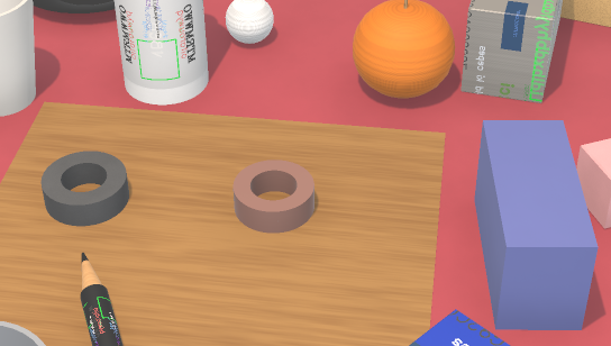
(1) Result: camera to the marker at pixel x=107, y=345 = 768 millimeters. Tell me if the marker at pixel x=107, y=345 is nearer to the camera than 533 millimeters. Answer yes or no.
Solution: No.
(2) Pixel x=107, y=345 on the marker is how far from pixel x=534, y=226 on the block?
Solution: It comes to 292 millimeters.
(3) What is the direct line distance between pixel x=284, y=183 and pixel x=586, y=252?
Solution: Straight line: 253 millimeters.
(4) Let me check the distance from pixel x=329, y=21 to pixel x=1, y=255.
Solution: Straight line: 410 millimeters.
